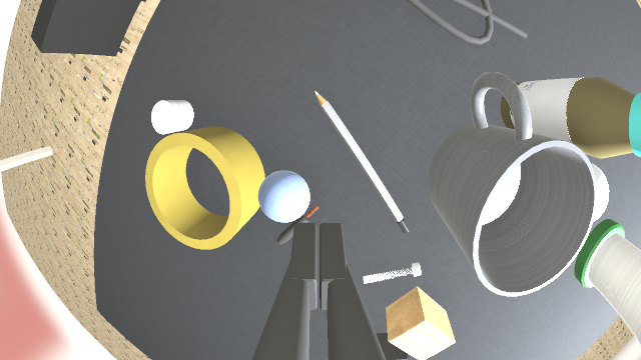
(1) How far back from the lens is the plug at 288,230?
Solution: Approx. 0.215 m.
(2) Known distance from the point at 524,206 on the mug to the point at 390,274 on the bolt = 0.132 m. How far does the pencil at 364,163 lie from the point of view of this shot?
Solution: Approx. 0.191 m.
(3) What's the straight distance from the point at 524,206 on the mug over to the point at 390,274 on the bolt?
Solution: 0.132 m.
